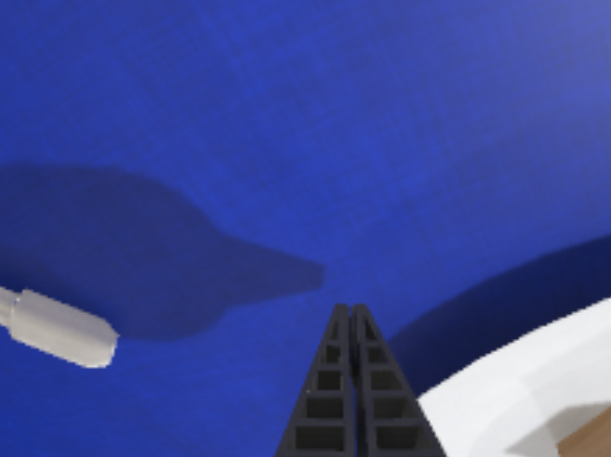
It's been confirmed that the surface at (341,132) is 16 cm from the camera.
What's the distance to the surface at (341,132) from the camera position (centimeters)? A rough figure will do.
16 cm
